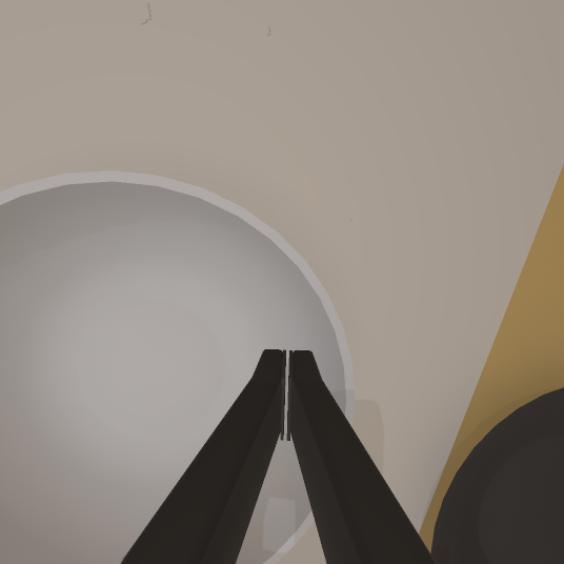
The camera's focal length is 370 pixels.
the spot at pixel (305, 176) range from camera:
15.4 cm
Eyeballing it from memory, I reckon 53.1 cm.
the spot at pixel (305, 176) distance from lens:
15.4 cm
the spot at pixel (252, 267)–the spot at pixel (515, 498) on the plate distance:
17.6 cm
